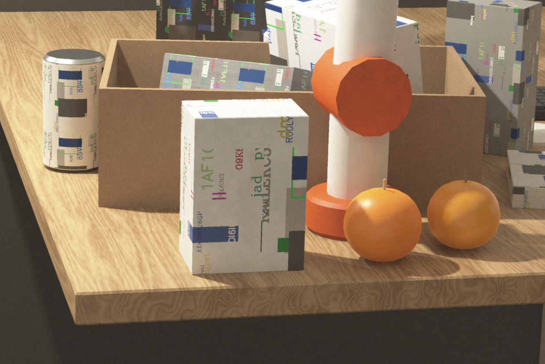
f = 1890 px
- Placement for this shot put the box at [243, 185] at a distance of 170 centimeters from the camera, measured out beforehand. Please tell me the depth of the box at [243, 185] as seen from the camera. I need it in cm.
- 170 centimeters
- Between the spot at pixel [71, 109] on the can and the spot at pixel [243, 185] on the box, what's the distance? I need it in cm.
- around 38 centimeters
